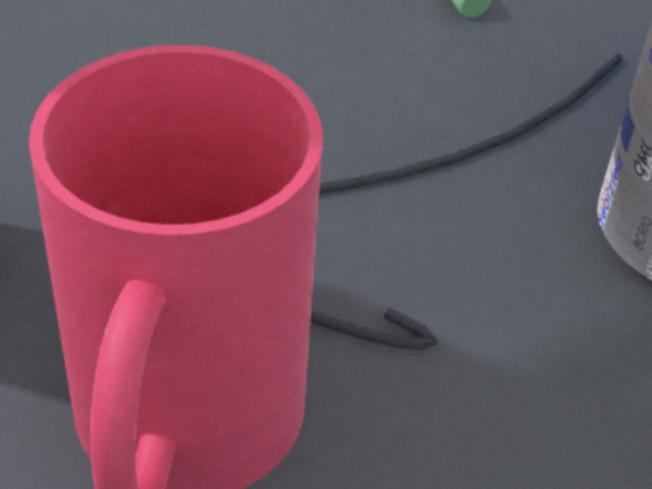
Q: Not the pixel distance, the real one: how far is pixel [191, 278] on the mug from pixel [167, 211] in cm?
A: 7.8 centimeters.
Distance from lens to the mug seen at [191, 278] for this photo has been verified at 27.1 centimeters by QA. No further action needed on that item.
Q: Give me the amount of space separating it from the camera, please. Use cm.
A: 27.1 centimeters.
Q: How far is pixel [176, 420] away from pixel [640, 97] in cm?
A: 17.8 centimeters.
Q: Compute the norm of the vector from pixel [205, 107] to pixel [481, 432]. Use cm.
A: 12.8 centimeters.
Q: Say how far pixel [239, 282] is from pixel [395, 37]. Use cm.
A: 24.3 centimeters.
